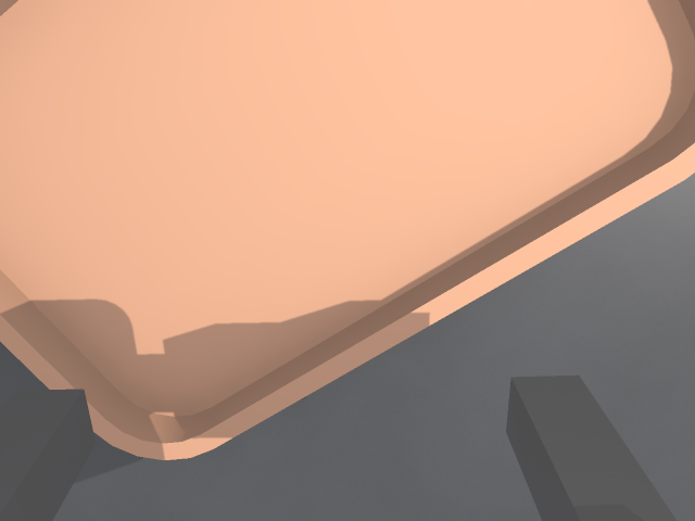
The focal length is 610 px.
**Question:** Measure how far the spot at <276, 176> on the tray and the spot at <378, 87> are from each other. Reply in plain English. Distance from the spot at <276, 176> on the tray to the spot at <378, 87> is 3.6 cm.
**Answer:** Straight-line distance, the spot at <276, 176> on the tray to the spot at <378, 87>: 3.6 cm.

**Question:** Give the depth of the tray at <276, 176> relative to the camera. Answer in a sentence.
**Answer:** Seen from the camera, the tray at <276, 176> lies at a depth of 16.5 cm.

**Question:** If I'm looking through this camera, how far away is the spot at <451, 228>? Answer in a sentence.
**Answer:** The distance from the camera to the spot at <451, 228> is 17 cm.

